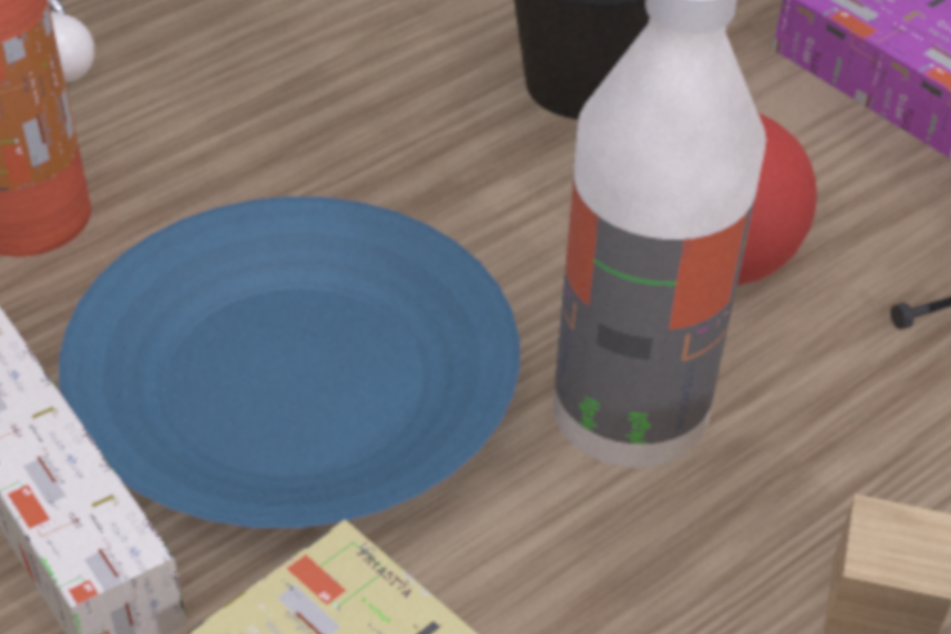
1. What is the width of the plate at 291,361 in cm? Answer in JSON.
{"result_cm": 19.4}
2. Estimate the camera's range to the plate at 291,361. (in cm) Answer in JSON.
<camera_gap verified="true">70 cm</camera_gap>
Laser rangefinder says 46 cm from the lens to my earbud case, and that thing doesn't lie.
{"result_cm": 70}
